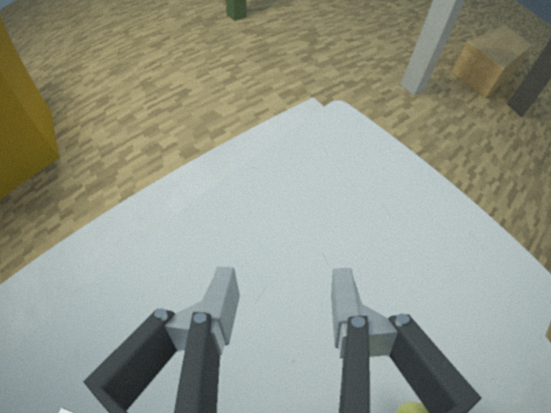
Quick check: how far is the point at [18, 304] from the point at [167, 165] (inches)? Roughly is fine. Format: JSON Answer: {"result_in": 35}
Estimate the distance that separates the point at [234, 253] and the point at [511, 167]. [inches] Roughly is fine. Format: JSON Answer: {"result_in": 56}
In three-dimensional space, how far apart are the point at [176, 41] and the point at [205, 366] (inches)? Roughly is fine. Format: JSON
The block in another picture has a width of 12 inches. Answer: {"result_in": 68}
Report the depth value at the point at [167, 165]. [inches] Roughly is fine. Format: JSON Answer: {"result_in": 42}
